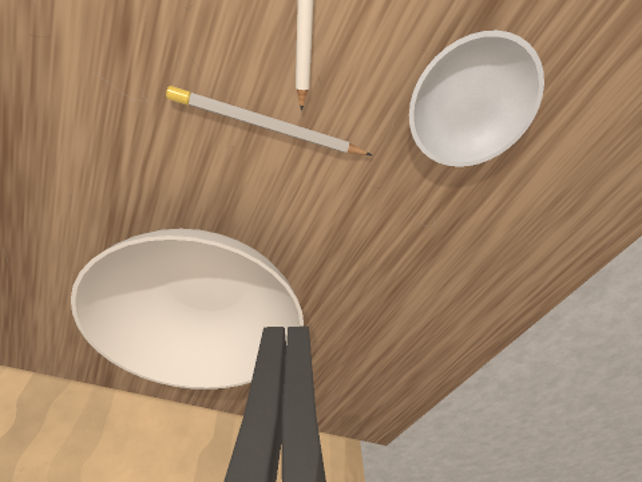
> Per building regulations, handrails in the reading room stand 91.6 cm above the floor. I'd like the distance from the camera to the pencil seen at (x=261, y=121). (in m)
0.24 m
